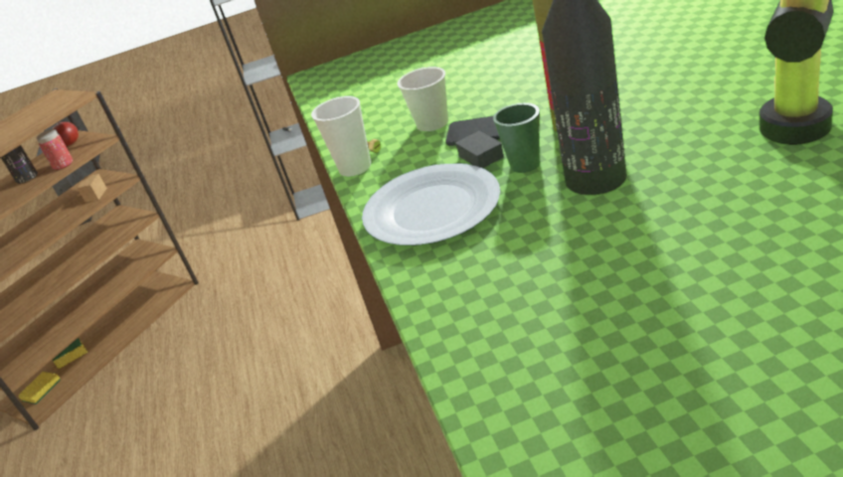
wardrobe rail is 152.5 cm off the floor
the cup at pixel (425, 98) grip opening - 7.2 cm.
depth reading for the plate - 115.9 cm.
